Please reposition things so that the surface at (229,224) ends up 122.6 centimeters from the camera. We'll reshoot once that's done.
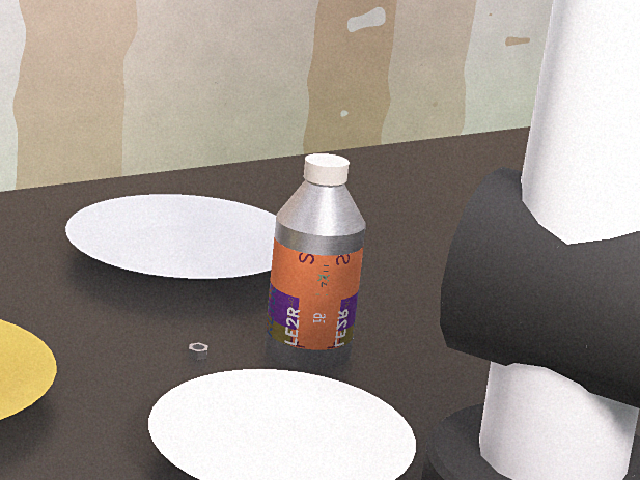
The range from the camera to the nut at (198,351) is 93.4 centimeters.
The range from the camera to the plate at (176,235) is 114.9 centimeters.
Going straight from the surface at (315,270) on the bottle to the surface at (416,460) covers 15.2 centimeters.
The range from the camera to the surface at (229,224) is 117.6 centimeters.
